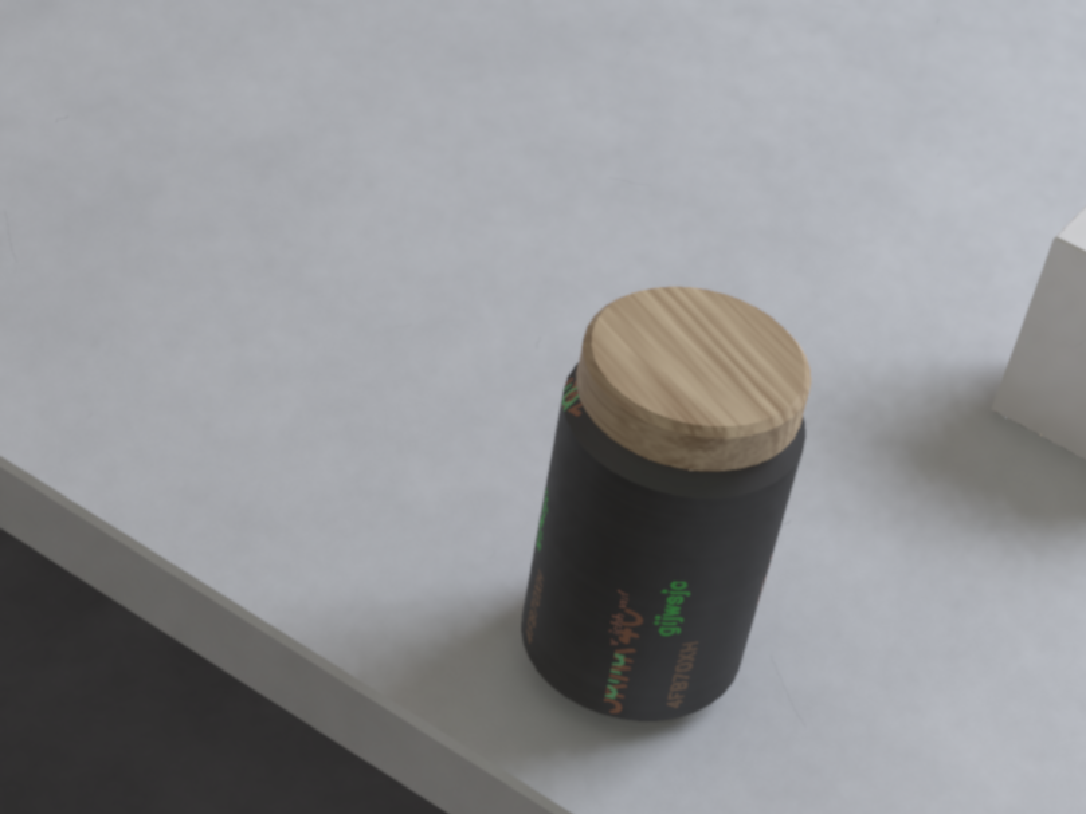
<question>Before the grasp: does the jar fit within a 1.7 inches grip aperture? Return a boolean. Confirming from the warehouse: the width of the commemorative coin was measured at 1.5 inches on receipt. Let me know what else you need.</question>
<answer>false</answer>
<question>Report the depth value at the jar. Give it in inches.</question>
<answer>approx. 21.1 inches</answer>
